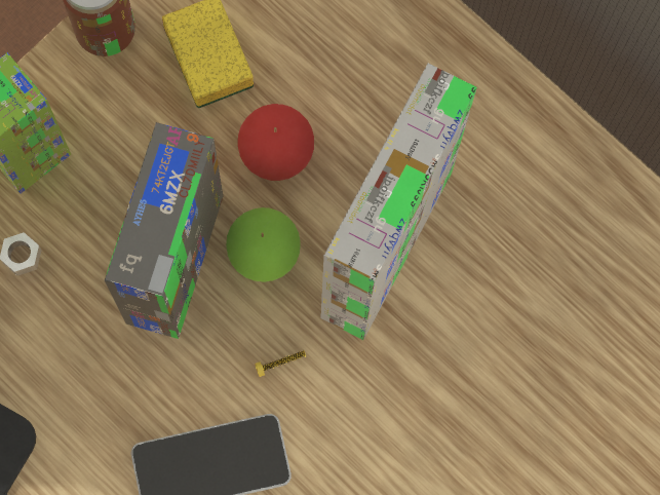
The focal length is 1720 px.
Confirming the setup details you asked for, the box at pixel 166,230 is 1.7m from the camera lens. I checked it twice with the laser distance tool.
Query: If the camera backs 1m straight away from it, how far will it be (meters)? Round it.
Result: 2.7m.
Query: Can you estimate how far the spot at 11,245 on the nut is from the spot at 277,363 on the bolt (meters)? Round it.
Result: 0.3m.
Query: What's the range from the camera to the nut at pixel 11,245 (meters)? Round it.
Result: 1.9m.
